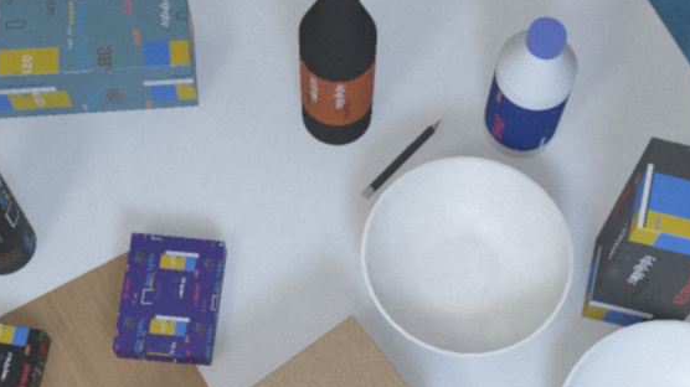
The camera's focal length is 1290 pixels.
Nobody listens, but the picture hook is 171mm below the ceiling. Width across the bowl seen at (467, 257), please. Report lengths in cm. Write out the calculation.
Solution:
Depth ≈ 103.2 cm
Edges: (361, 256), (572, 256)
Size in the image = 572 − 361 = 211 px
Actual size = depth × size in the image / focal length = 103.2 × 211 / 1290 = 16.9 cm
